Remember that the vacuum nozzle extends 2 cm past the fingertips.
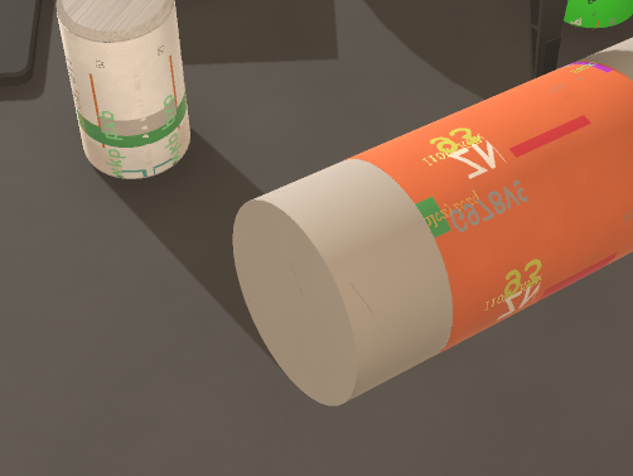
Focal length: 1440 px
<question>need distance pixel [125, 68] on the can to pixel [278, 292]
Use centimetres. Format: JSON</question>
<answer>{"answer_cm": 33}</answer>
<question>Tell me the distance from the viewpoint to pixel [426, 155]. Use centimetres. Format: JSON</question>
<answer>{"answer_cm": 50}</answer>
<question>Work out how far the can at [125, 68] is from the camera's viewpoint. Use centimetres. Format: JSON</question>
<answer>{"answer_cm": 80}</answer>
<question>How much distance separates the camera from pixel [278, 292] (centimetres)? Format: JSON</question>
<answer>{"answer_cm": 50}</answer>
